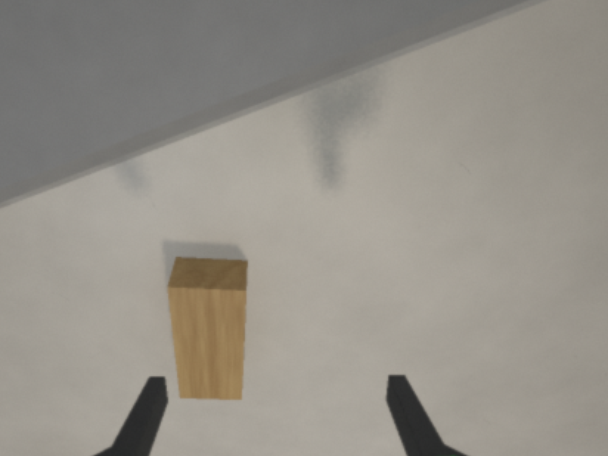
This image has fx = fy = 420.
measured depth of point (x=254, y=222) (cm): 22
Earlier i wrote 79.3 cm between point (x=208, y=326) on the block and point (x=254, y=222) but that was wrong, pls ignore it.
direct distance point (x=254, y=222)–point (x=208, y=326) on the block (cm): 6.3
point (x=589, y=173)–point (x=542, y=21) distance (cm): 8
